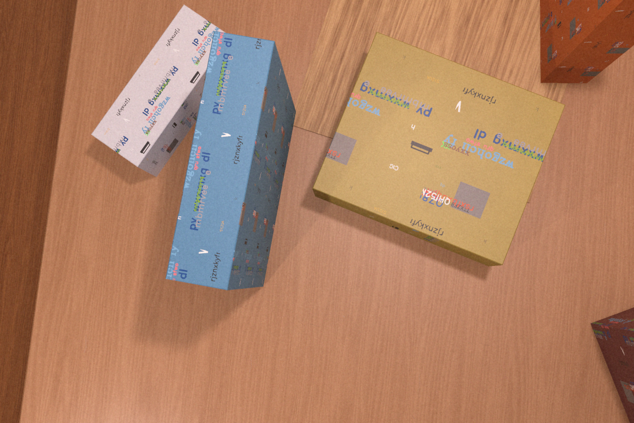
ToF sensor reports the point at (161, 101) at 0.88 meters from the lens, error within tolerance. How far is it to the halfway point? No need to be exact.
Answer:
0.44 meters
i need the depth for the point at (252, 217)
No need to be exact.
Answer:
about 0.73 meters
